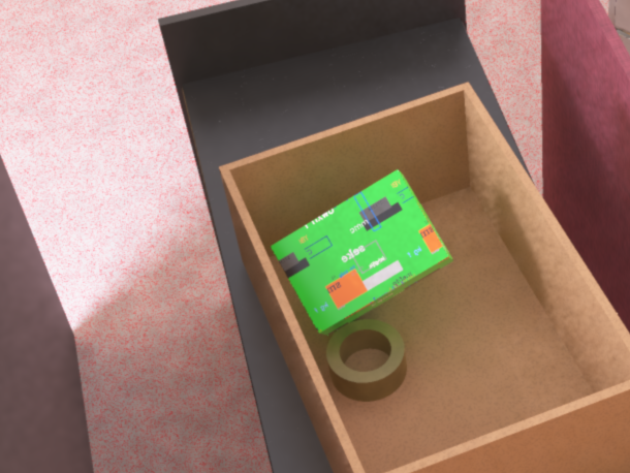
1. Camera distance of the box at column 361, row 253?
2.14 m
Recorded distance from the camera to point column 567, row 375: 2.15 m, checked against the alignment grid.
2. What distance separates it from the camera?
2.15 m
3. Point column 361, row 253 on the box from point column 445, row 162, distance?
0.29 m
